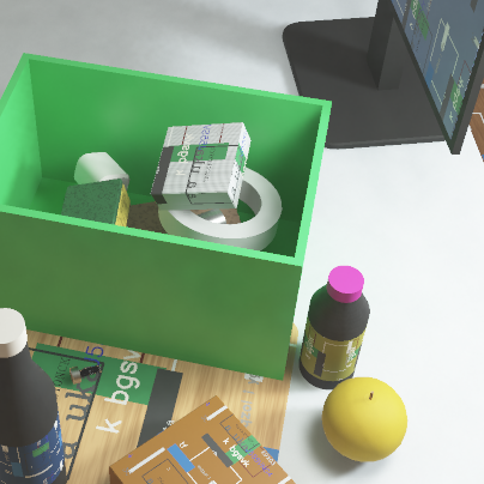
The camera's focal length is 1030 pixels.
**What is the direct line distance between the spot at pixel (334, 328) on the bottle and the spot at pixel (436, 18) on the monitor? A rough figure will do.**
Approx. 31 centimeters

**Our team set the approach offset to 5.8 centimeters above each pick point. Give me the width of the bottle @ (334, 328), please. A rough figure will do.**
Approx. 5 centimeters

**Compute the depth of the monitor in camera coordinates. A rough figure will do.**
Approx. 97 centimeters

